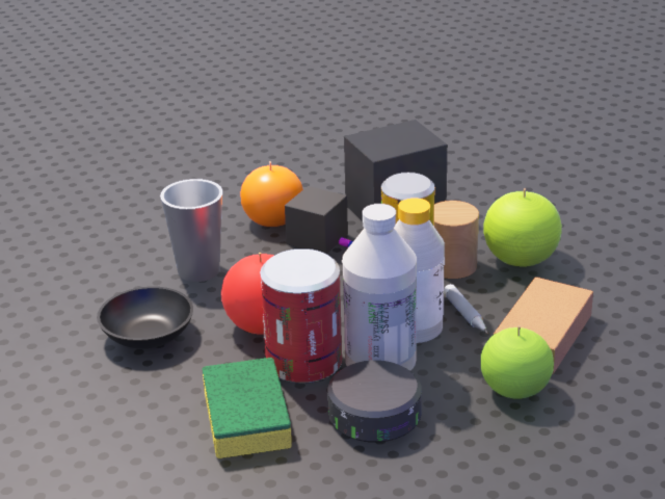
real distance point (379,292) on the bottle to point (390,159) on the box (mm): 287
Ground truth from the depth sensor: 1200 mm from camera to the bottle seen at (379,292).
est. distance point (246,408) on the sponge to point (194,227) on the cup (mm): 267
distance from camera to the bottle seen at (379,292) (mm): 1200
